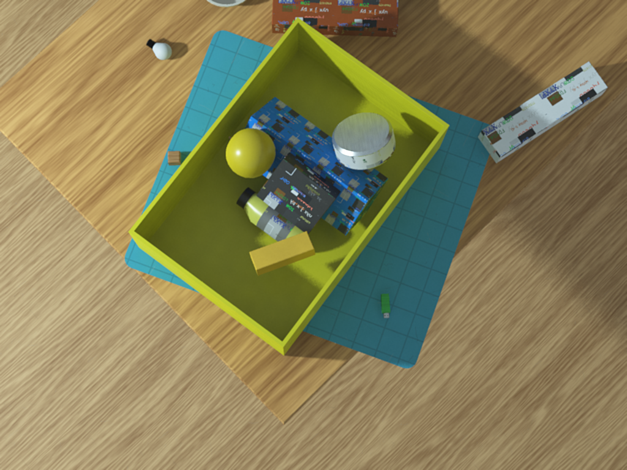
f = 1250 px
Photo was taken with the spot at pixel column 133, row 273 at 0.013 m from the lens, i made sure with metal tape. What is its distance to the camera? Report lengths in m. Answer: About 2.58 m, going by the photo. Is 0.013 m a typo?
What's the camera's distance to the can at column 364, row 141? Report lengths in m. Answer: 1.71 m.
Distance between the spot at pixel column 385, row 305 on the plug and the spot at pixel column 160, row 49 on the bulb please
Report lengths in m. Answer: 0.5 m.
